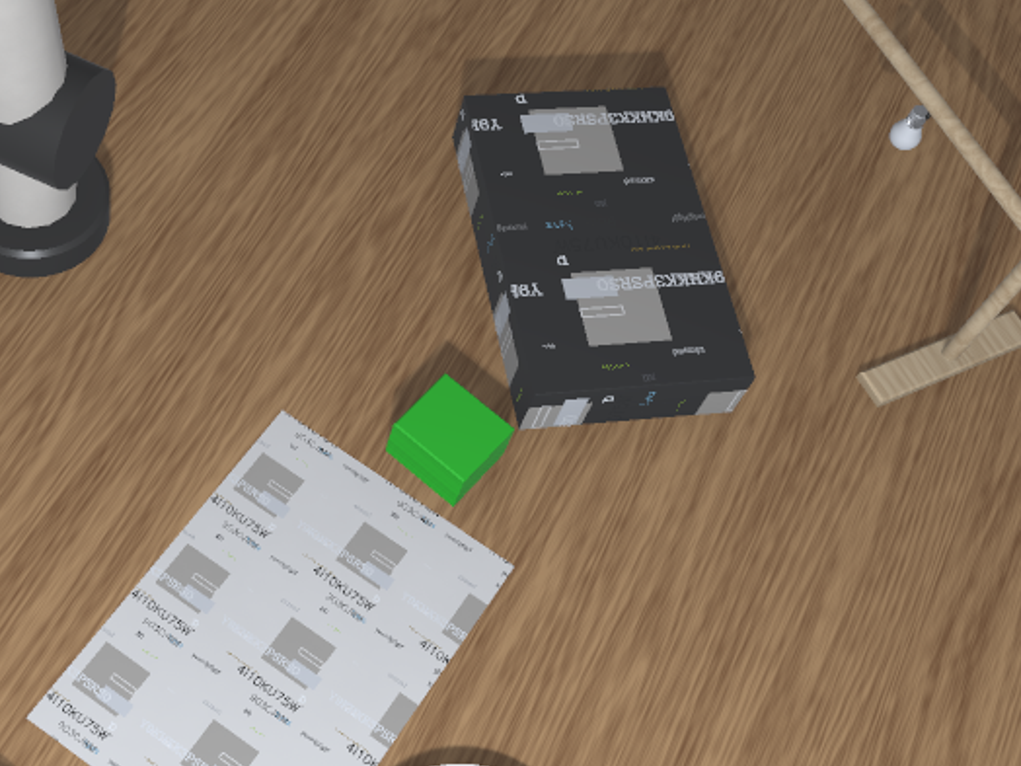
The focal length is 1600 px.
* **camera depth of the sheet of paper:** 112 cm
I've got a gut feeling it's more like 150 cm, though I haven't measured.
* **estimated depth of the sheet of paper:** 112 cm
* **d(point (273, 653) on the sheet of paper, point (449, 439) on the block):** 20 cm
